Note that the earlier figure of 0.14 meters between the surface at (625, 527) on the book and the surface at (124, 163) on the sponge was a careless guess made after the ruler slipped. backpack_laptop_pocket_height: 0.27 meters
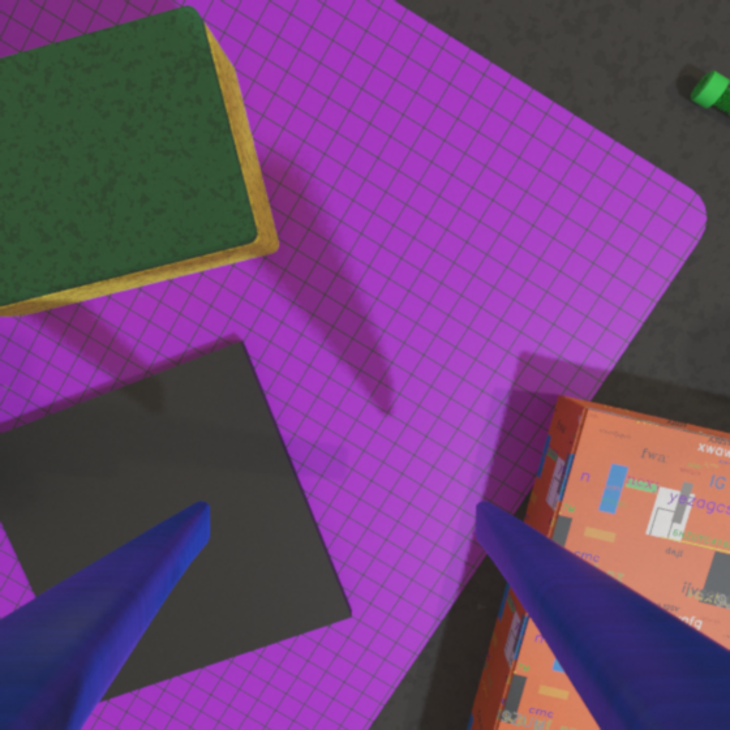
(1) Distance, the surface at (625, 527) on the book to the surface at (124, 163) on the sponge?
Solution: 0.18 meters
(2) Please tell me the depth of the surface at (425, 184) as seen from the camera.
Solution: 0.18 meters
